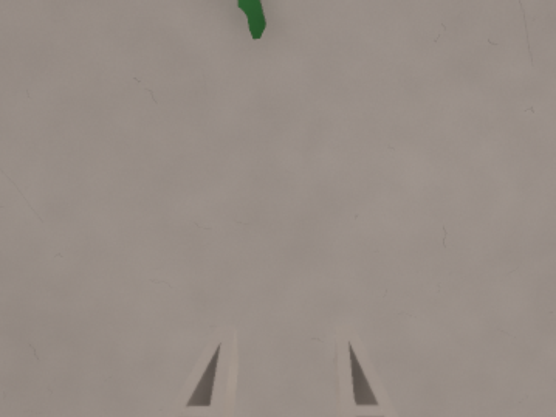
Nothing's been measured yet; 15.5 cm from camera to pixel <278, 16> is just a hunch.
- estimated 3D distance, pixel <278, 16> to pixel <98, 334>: 14.5 cm
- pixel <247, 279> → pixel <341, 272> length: 3.5 cm
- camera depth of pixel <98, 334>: 25.1 cm
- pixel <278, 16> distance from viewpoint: 18.1 cm
